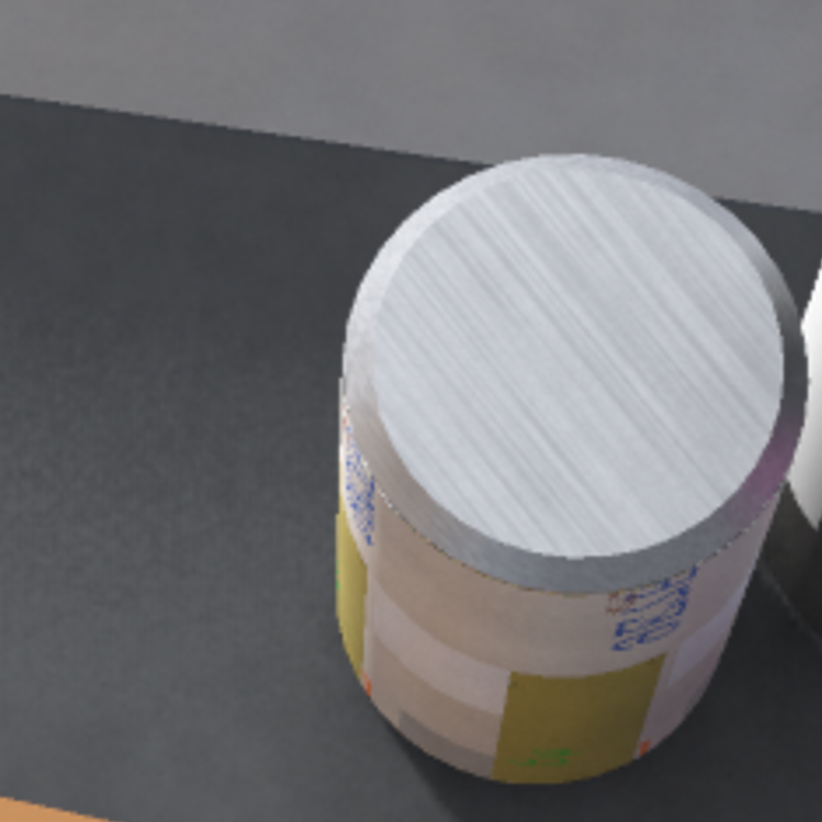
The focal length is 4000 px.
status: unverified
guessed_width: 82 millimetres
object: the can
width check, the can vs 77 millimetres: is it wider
no

